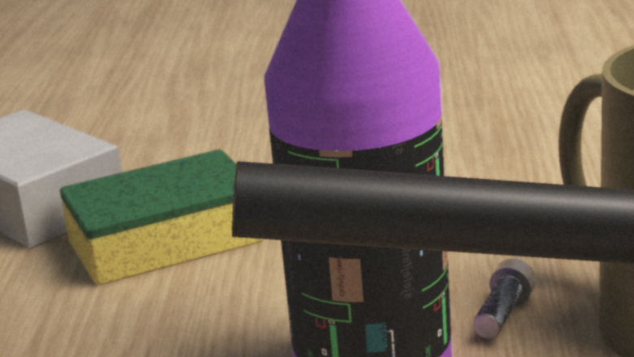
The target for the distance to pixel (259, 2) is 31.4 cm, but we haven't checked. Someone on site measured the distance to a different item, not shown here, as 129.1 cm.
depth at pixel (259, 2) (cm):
102.4
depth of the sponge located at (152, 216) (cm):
60.4
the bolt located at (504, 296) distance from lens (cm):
53.8
